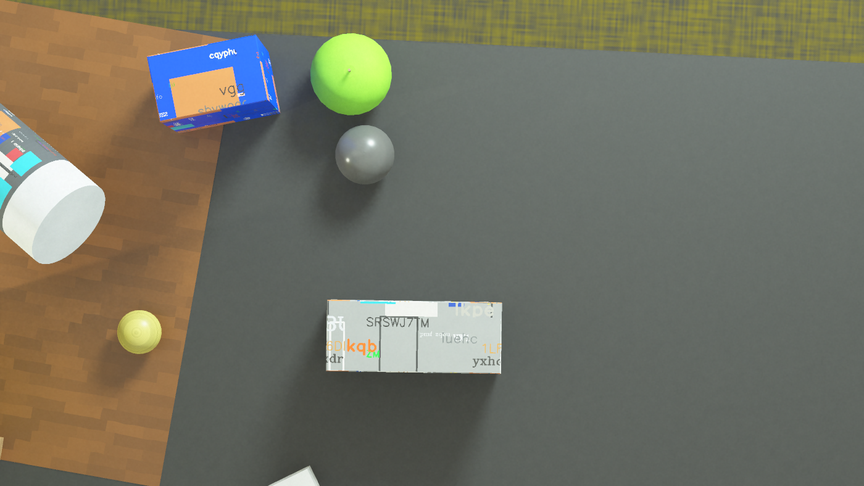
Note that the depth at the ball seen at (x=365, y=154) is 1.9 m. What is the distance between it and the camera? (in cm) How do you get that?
Distance from the camera = 190.0 cm, as given
No estimate is needed, so the answer is 190.0 cm.
